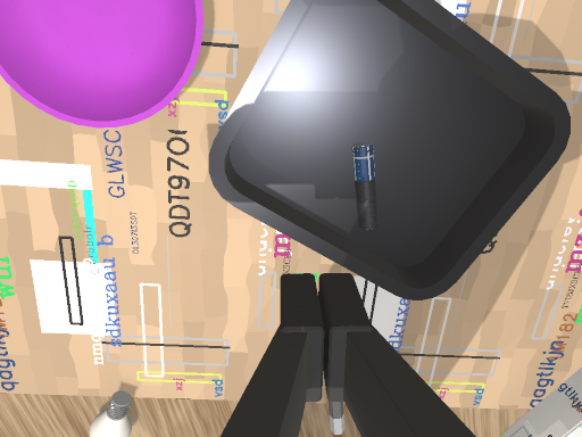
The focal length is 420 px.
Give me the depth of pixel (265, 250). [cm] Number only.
23.5
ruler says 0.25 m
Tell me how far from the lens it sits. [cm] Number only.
25
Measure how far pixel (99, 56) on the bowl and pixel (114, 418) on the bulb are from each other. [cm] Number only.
21.7
